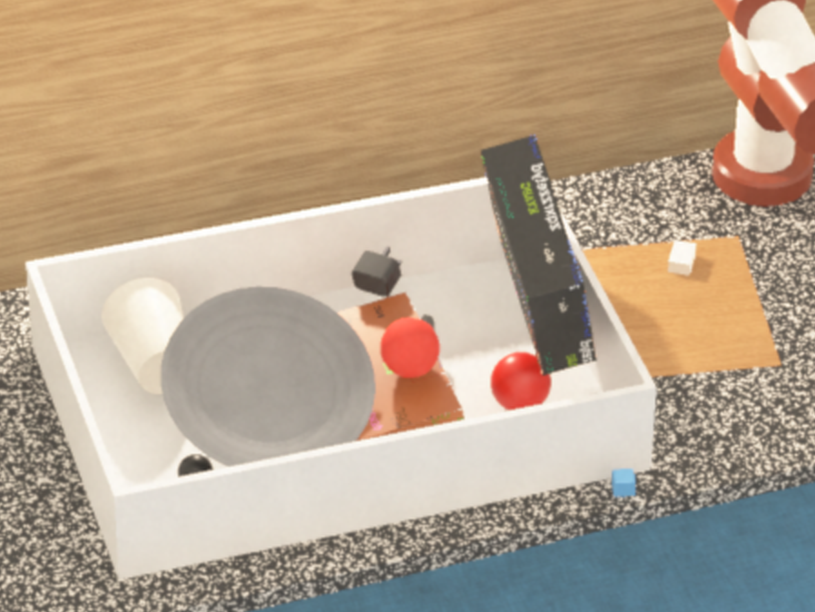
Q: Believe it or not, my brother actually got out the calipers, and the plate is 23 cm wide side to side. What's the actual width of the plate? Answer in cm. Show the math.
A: True size ≈ 23.0 cm (as stated)
There's nothing to calculate: the width is 23.0 cm.
